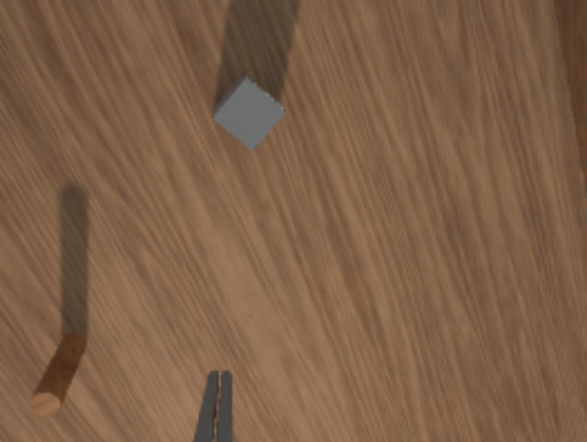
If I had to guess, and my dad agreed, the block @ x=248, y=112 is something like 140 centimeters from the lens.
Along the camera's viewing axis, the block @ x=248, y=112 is 26.8 centimeters out.
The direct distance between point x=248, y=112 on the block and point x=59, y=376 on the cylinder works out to 21.2 centimeters.
